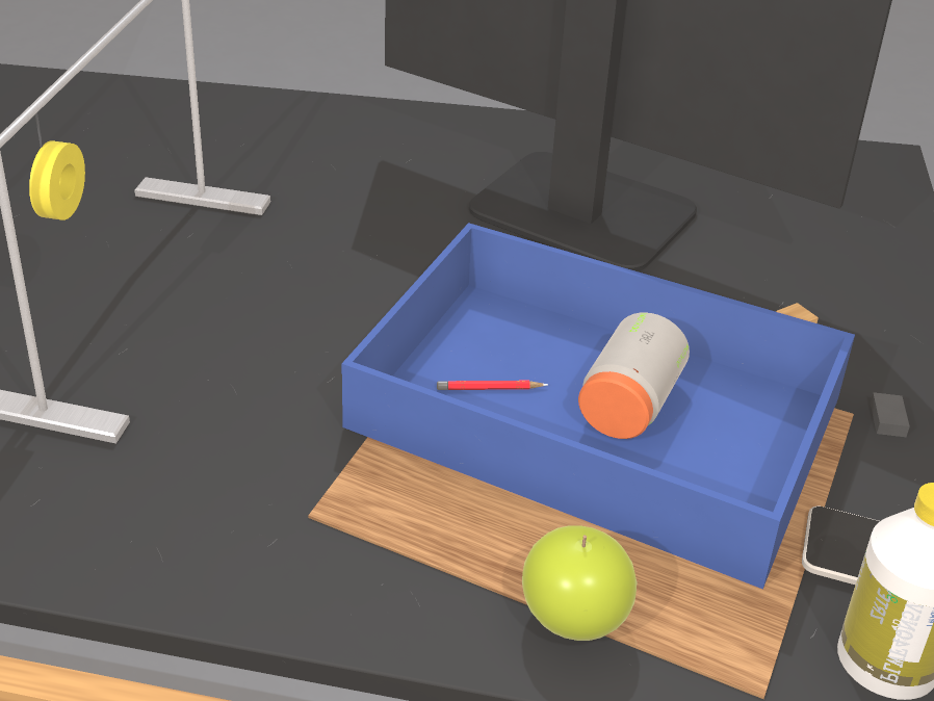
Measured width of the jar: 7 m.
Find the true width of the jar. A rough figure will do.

I think there's been a mix-up: it looks like 7 cm, not 7 m.

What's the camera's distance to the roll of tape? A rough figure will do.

It's about 111 cm away.

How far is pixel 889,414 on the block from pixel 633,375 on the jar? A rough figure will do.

They're about 25 cm apart.

